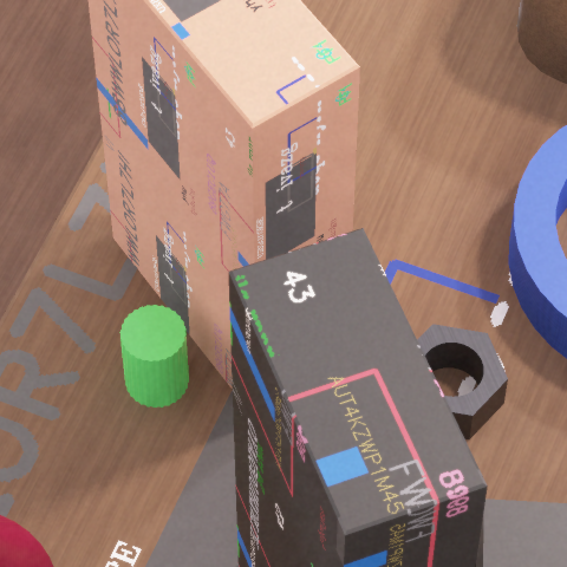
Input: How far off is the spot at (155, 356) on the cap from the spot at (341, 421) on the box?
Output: 19.1 cm
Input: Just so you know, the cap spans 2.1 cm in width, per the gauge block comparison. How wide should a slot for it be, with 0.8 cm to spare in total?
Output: 2.9 cm
